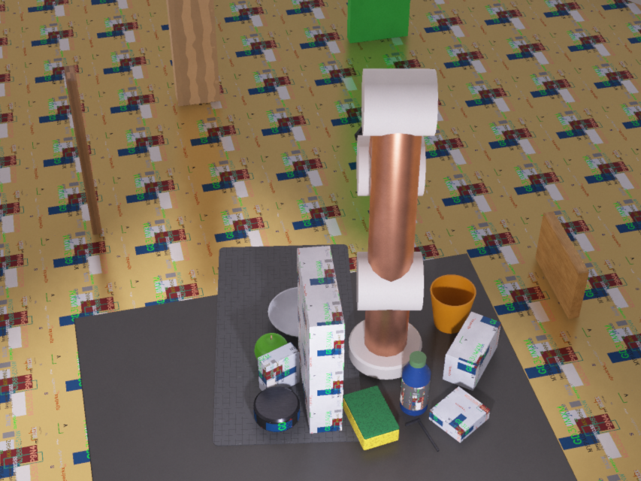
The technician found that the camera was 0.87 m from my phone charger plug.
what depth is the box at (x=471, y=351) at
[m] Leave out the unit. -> 2.15
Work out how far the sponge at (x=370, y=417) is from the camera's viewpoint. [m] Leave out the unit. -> 2.08
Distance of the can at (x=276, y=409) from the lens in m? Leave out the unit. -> 2.09
